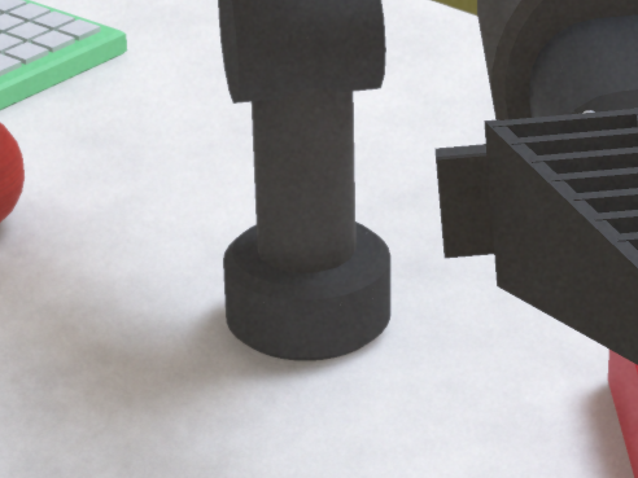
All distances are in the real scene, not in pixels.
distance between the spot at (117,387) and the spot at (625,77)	427 millimeters
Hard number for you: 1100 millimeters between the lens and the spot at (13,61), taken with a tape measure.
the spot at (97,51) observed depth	1129 millimeters
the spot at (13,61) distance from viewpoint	1100 millimeters
